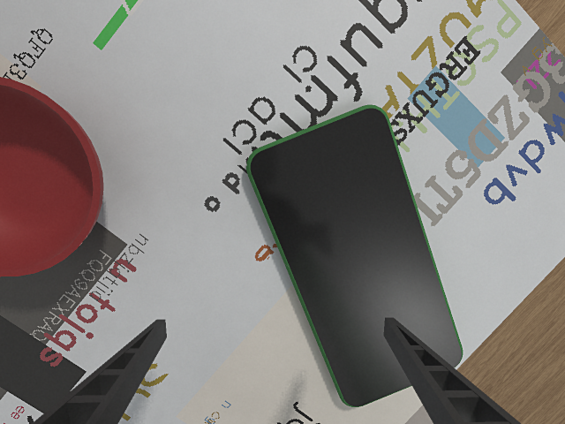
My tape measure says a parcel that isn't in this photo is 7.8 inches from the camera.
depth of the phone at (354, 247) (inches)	6
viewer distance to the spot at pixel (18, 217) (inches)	6
